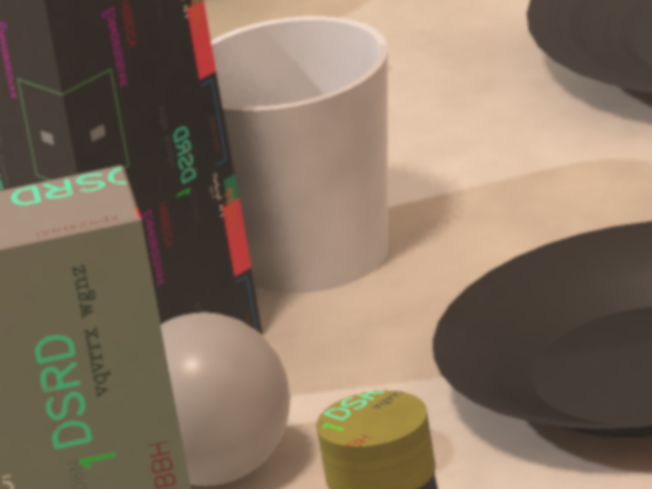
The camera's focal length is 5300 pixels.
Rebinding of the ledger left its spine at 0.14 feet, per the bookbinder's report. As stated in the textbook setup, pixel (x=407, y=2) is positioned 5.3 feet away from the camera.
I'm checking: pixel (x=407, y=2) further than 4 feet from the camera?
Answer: Yes.
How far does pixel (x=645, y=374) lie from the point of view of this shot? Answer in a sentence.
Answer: The depth of pixel (x=645, y=374) is 4.5 feet.
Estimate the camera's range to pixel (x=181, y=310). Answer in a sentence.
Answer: Measured from the camera, pixel (x=181, y=310) is 4.6 feet away.
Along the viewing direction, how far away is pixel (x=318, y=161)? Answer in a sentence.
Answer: The camera sees pixel (x=318, y=161) at a depth of 4.7 feet.
